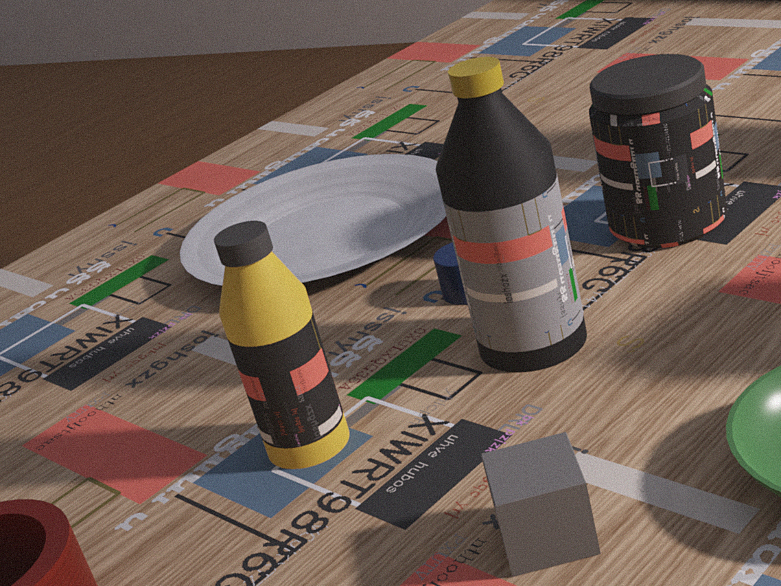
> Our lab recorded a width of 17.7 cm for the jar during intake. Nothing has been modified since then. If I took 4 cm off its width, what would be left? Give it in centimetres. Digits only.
13.7
